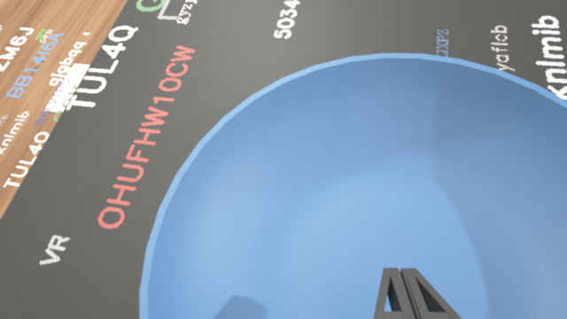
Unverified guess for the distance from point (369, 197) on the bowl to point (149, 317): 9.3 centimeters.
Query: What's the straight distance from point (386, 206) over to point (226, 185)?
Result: 7.2 centimeters
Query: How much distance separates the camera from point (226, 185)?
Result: 17 centimeters
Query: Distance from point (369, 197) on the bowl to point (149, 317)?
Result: 10.3 centimeters
